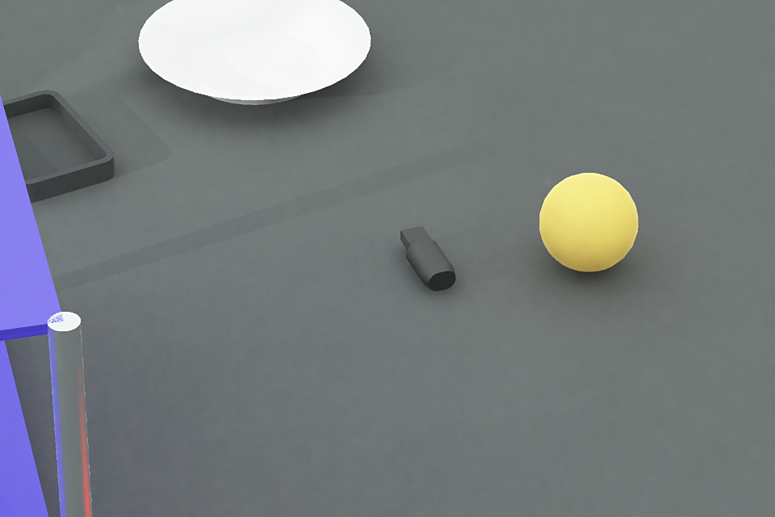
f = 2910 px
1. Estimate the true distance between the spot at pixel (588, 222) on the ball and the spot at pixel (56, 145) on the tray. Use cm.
about 33 cm
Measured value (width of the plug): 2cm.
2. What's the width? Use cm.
2 cm
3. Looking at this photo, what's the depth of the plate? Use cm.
about 190 cm
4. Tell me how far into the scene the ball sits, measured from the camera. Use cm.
about 166 cm
